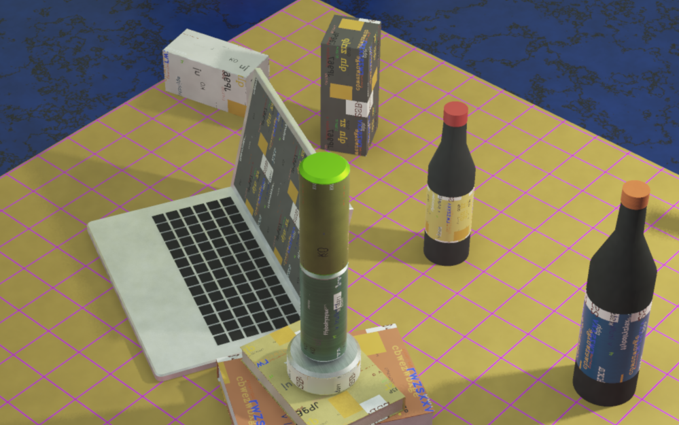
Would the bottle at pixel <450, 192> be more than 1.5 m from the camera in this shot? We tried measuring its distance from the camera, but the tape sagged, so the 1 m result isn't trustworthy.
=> yep
